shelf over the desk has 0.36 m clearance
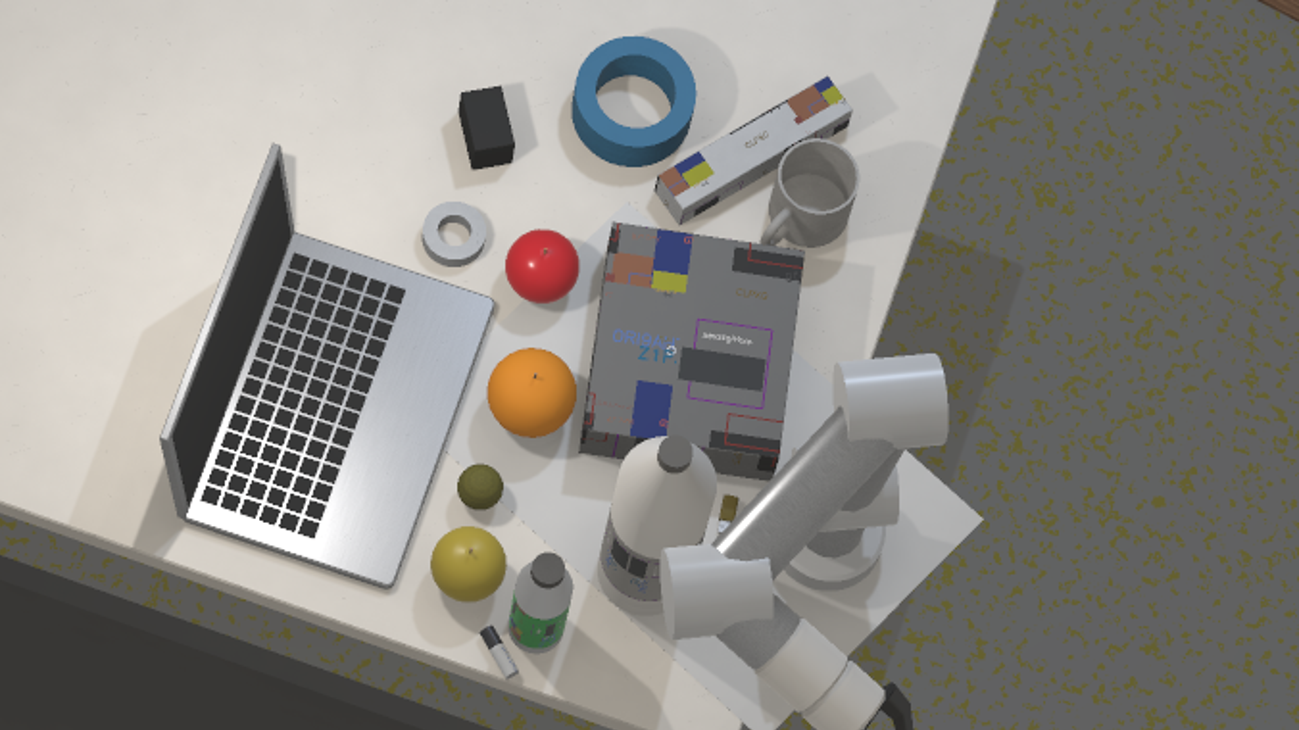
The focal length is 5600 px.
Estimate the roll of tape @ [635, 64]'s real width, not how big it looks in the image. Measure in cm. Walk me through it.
Depth ~ 527.8 cm
Edge pixels: (573, 101), (694, 101)
Size in pixels = 694 - 573 = 121 px
Physical size = depth * size in pixels / focal length = 527.8 * 121 / 5600 = 11.4 cm
